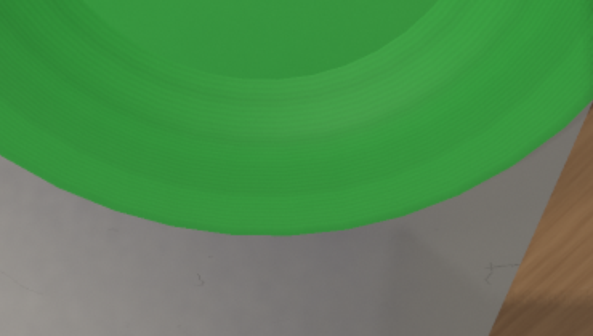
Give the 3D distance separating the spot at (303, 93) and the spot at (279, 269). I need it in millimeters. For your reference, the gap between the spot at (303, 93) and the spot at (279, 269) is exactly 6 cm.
60mm
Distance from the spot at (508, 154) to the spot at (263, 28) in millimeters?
56mm
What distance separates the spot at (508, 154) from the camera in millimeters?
153mm
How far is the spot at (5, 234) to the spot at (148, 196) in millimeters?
54mm
